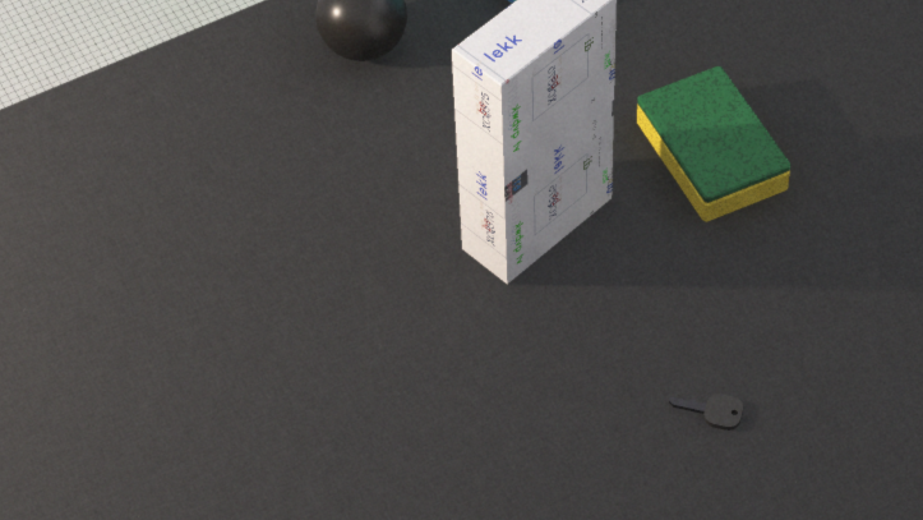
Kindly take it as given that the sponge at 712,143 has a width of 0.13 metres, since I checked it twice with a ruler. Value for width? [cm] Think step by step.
True span ~ 13.0 cm (as stated)
So the width is 13.0 cm.
